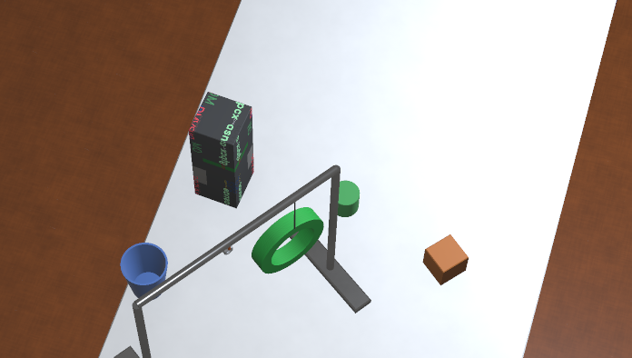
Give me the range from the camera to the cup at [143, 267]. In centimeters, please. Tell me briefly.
Estimated at 238 cm.
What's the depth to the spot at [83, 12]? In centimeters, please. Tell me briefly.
It's about 359 cm away.
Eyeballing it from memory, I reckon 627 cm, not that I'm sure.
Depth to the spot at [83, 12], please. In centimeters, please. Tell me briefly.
359 cm or so.
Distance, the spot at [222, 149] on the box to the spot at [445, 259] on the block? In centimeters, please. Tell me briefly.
About 37 cm.
